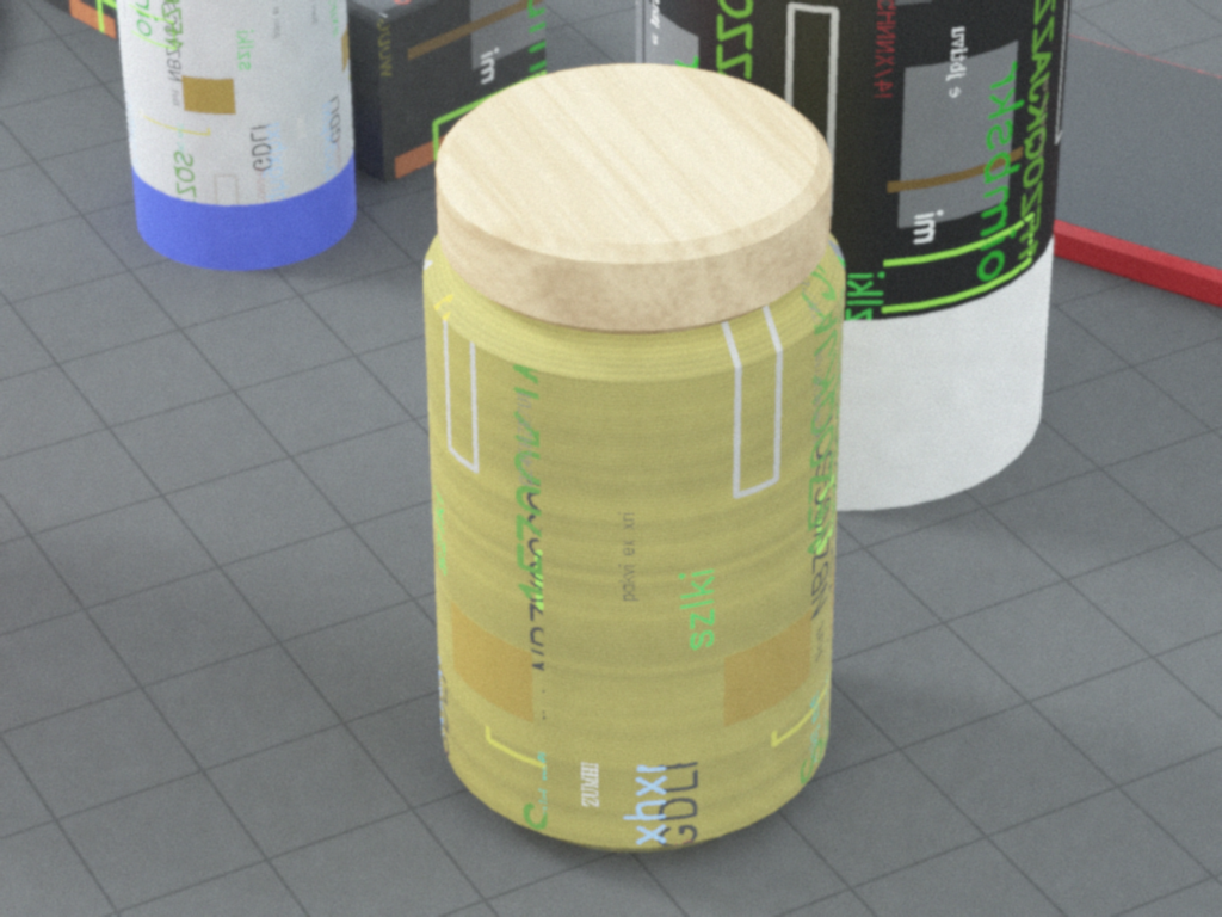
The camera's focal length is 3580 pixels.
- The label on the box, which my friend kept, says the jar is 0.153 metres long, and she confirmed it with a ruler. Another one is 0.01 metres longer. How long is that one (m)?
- 0.163 metres
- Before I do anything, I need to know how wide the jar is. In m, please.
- 0.078 metres
